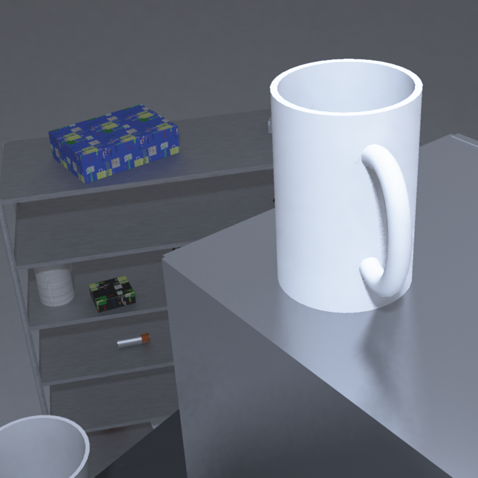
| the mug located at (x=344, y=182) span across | 64 mm |
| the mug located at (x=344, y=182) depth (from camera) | 384 mm |
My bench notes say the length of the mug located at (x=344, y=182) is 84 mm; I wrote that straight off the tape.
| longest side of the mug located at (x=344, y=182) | 84 mm |
